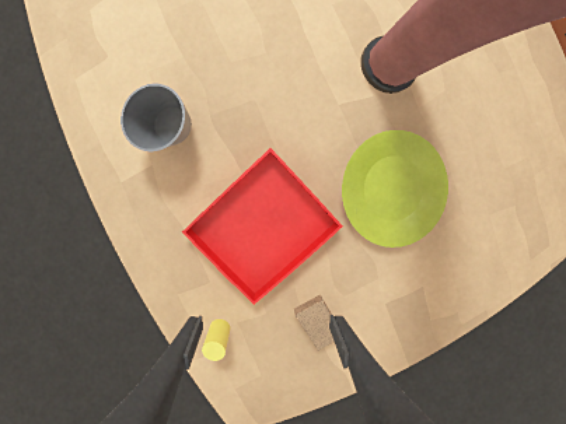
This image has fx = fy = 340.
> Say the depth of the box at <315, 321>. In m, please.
Around 0.497m.
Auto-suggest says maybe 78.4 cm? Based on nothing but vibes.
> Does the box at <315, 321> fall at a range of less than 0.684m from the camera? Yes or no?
Yes.
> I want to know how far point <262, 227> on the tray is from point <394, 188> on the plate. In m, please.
Around 0.209m.
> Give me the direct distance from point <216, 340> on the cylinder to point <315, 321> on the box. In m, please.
Around 0.153m.
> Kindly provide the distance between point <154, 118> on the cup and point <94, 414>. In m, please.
Around 1.61m.
